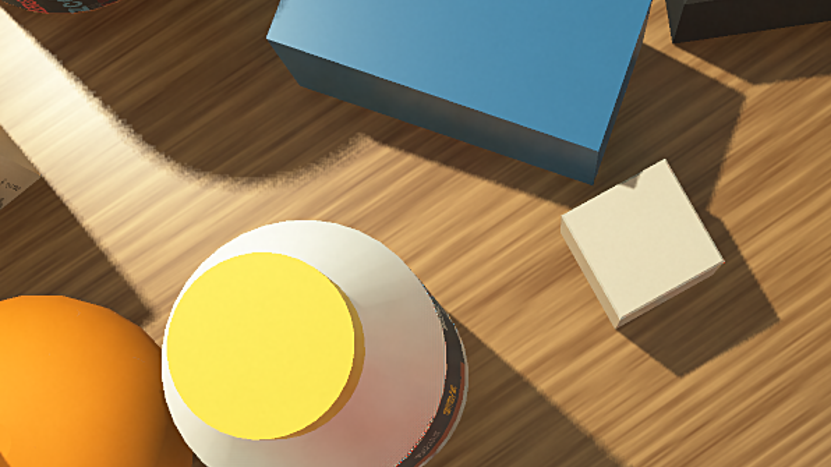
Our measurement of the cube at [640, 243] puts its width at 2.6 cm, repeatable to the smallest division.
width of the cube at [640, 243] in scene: 2.6 cm
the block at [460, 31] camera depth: 27.7 cm
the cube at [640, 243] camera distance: 28.5 cm
